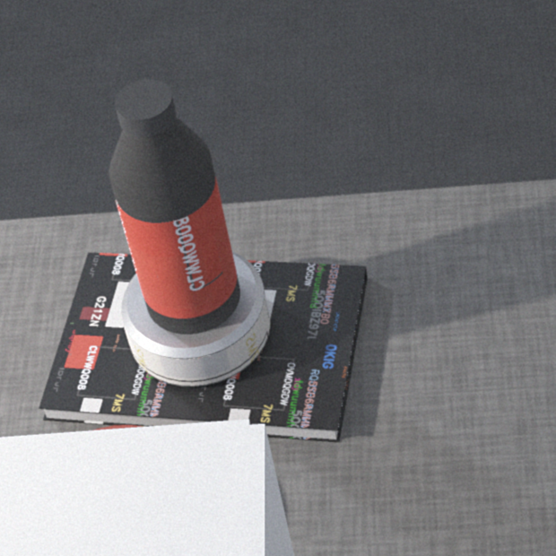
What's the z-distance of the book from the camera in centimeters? 98.3 centimetres
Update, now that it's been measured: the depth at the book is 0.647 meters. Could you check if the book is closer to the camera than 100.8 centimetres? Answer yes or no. yes
